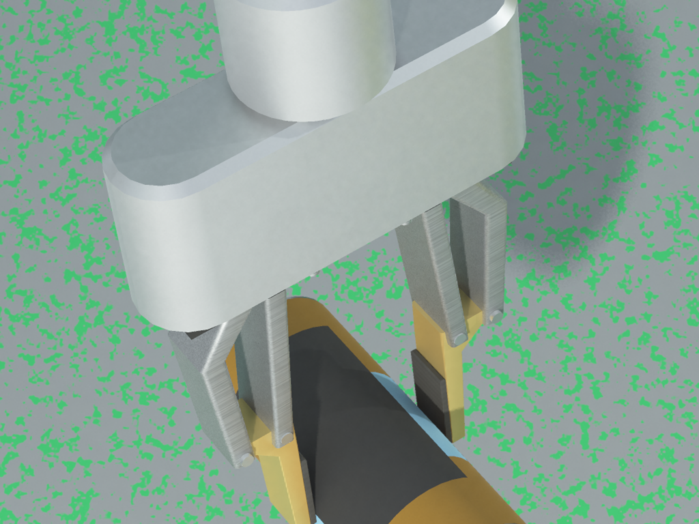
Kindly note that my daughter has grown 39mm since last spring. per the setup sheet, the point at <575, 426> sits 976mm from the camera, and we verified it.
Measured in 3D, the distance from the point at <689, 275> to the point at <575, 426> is 71mm.
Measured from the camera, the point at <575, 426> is 976mm away.
